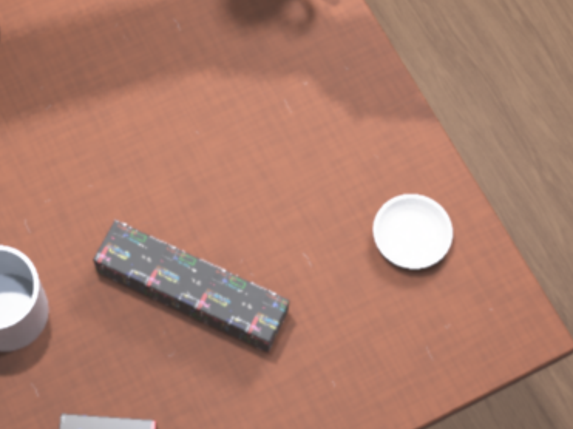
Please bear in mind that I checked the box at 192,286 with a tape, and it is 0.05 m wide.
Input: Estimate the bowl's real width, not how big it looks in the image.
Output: 0.07 m
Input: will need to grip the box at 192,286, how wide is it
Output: 0.05 m
